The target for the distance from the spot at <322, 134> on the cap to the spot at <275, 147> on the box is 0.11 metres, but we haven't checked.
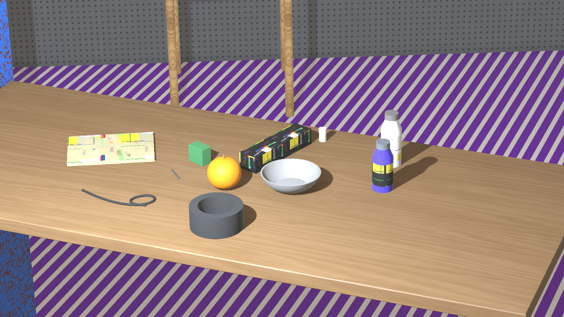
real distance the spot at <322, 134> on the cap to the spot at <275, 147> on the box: 0.15 metres
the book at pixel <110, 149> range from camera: 3.81 metres
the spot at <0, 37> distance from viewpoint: 4.09 metres
